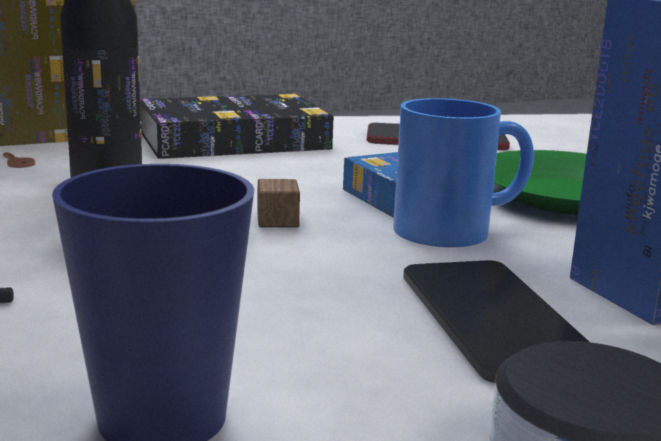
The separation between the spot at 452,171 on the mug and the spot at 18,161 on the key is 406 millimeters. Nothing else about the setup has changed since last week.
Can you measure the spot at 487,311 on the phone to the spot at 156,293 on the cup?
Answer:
226 millimeters
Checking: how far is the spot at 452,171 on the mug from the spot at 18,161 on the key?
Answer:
406 millimeters
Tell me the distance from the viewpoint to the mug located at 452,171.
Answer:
590 millimeters
